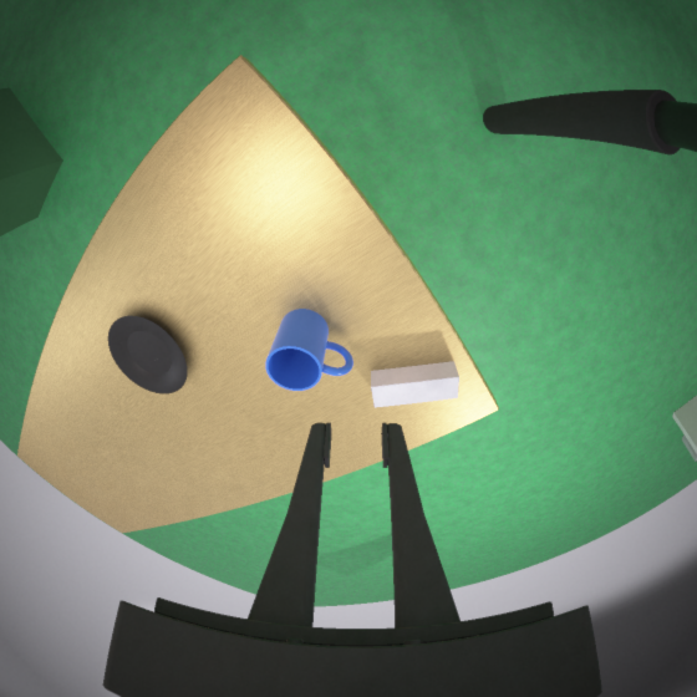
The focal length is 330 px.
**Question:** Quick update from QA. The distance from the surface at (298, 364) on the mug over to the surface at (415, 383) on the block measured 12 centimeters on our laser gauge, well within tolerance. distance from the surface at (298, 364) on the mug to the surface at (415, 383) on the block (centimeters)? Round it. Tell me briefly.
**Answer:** That's given as 12 centimeters.

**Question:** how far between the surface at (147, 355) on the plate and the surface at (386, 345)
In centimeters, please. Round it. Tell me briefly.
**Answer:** I get 29 centimeters.

